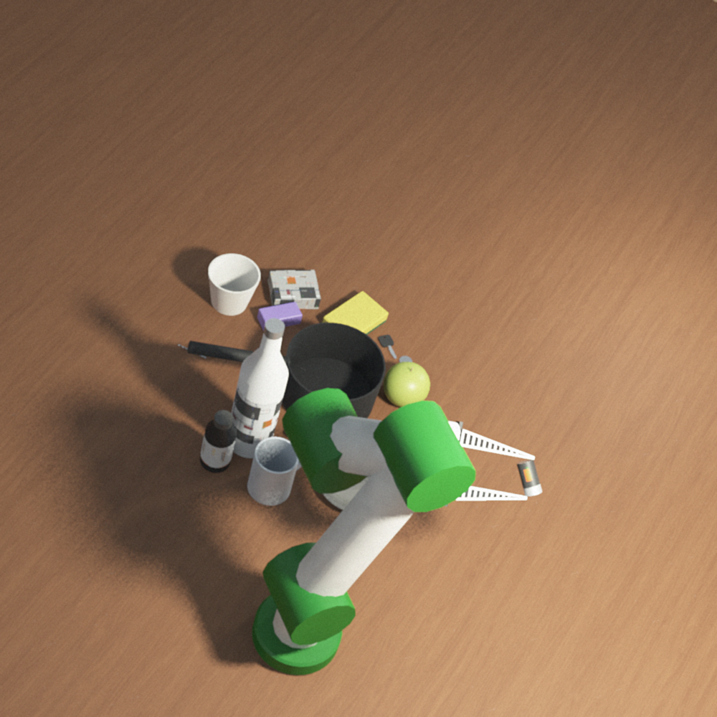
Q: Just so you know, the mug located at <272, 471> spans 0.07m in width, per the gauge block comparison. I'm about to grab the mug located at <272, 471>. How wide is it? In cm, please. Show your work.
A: Actual span ≈ 7.0 cm, as given
No estimate is needed, so the answer is 7.0 cm.
